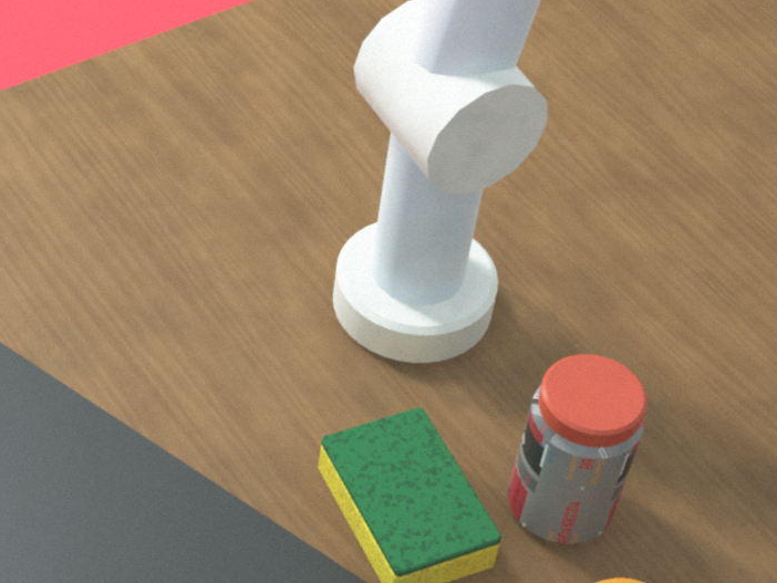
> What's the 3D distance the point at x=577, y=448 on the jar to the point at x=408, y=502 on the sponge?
approx. 106 millimetres
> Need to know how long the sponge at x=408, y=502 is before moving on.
approx. 109 millimetres
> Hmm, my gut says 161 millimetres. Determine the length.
approx. 109 millimetres
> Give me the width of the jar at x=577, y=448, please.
approx. 62 millimetres
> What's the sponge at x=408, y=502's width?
approx. 74 millimetres
